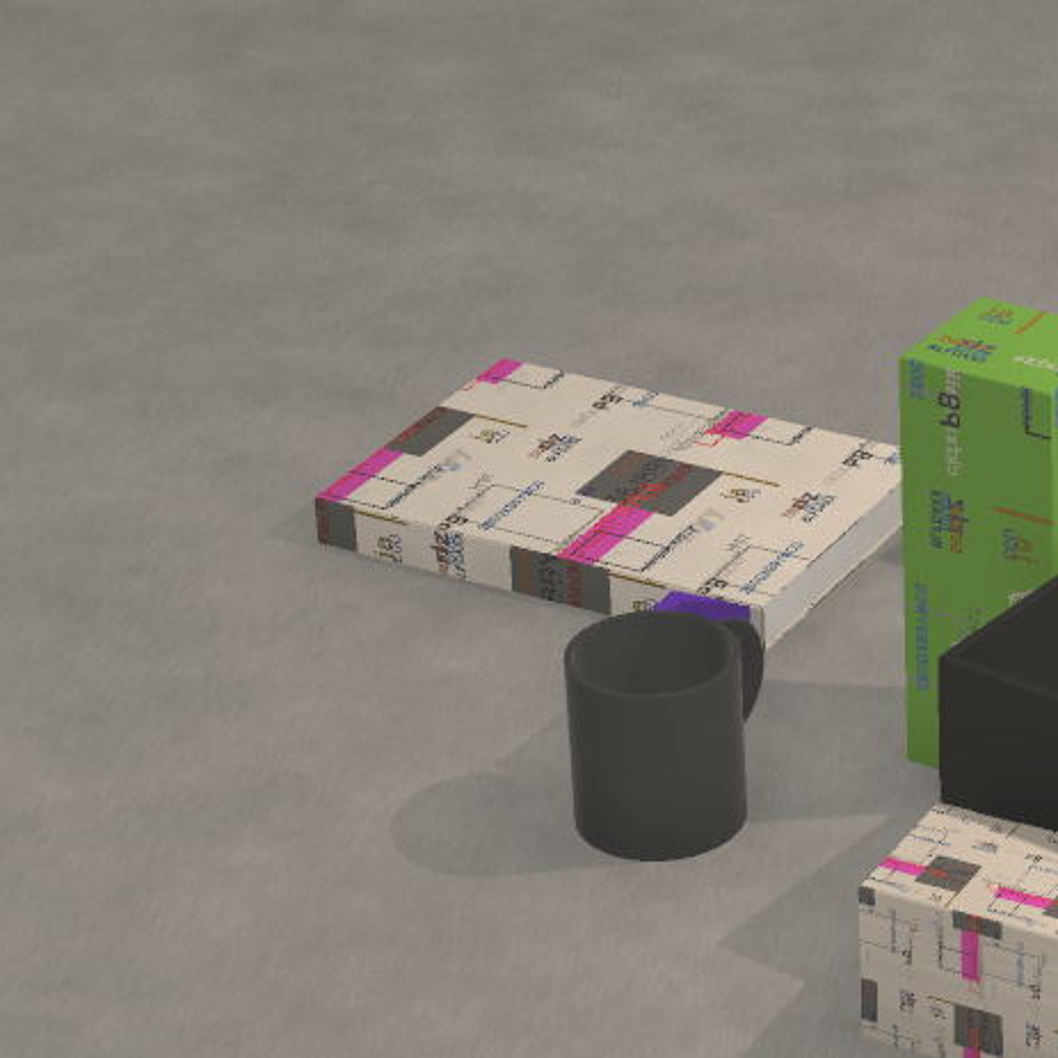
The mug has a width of 0.07m.
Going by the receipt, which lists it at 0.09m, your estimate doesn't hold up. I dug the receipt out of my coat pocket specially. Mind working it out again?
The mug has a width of 0.09m.
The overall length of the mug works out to 0.13m.
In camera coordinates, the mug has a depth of 2.21m.
